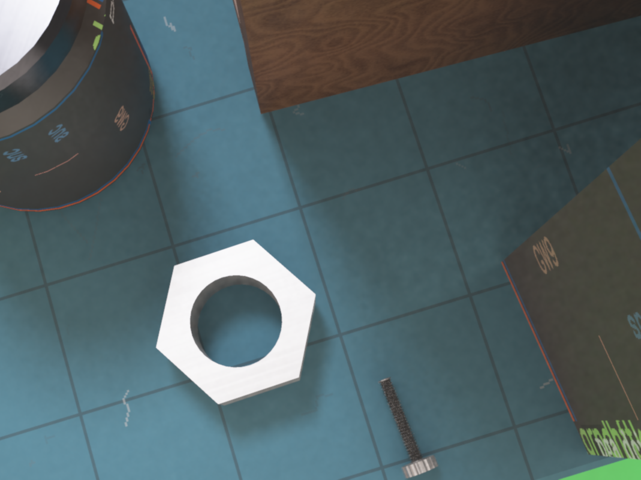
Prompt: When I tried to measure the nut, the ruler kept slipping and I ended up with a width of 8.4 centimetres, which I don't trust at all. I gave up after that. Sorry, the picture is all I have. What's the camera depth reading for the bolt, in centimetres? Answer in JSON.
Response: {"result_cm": 30.5}

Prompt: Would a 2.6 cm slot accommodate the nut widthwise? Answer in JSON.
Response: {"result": false}

